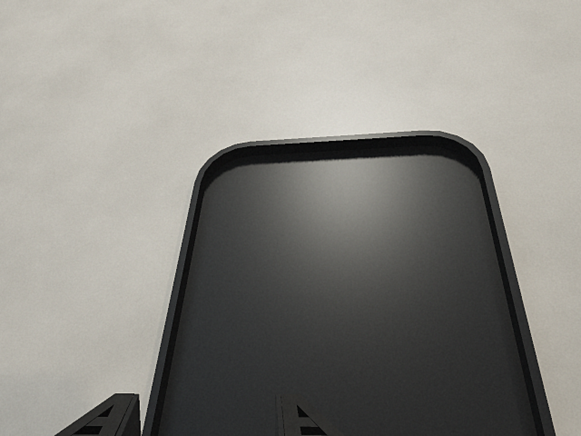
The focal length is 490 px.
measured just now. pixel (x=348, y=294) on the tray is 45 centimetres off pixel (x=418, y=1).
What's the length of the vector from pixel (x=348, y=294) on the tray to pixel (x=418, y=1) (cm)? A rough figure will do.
45 centimetres
